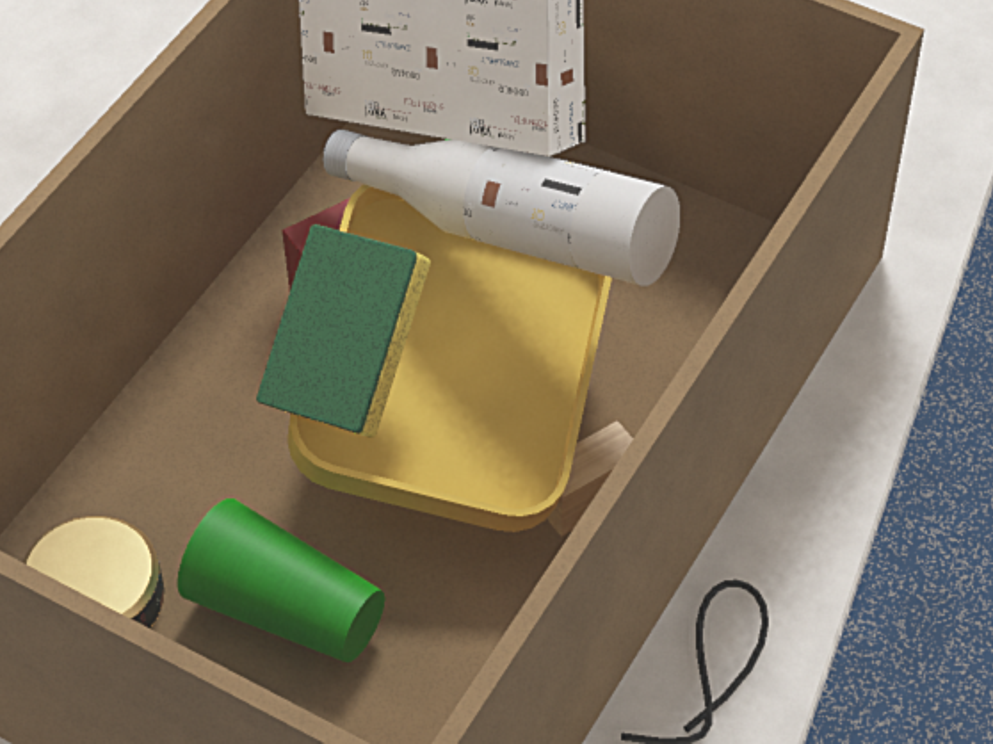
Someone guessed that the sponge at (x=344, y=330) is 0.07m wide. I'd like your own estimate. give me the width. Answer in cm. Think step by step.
Distance ~ 139.4 cm
Endpoints: (285, 310), (402, 347)
Apparent span = sqrt((402 - 285)**2 + (347 - 310)**2) = 123 px
Focal length ~ 2360 px
Real span = distance * apparent span / focal length = 139.4 * 123 / 2360 = 7.3 cm
